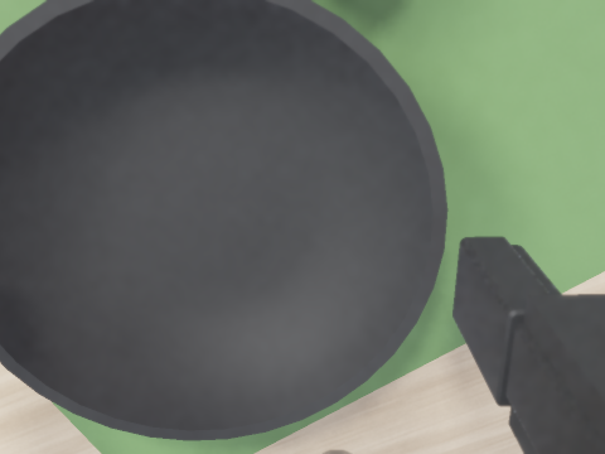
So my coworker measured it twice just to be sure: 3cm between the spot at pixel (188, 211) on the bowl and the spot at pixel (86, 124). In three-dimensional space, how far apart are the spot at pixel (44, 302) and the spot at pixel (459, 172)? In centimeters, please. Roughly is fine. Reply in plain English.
The vector from the spot at pixel (44, 302) to the spot at pixel (459, 172) has a length of 10cm.
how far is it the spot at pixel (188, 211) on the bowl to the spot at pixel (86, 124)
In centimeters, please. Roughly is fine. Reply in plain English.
The 3D distance between the spot at pixel (188, 211) on the bowl and the spot at pixel (86, 124) comes to 3cm.
